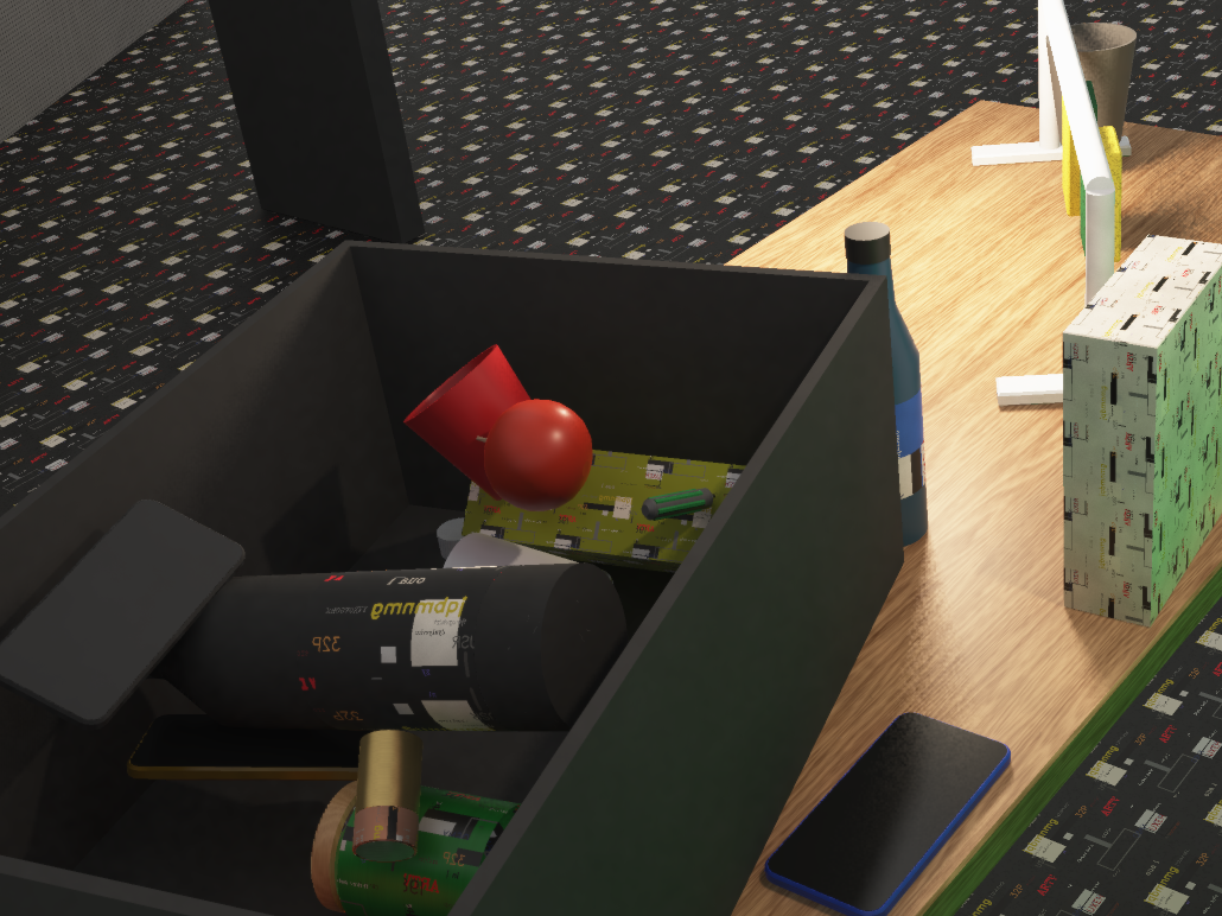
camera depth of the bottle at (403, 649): 93.3cm.
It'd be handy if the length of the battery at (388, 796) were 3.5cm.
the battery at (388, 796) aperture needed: 3.2cm.
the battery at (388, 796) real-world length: 6.7cm.
